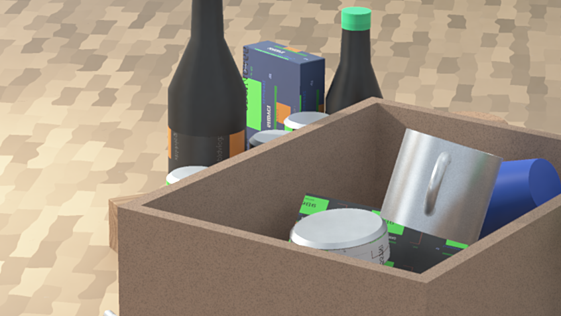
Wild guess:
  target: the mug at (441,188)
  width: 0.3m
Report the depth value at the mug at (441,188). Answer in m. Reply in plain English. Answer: In camera coordinates, the mug at (441,188) has a depth of 1.88m.
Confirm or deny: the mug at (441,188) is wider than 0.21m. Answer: No.
